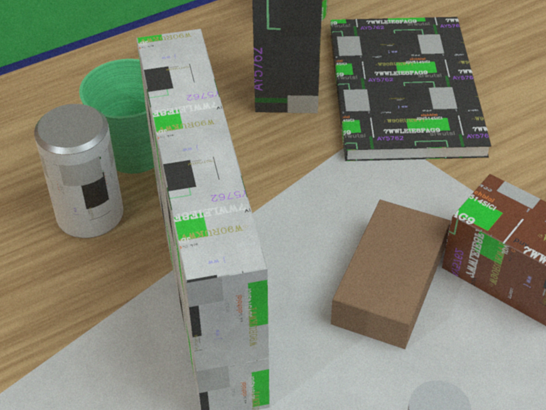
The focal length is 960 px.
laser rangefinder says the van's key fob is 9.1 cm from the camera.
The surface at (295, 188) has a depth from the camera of 97.4 cm.
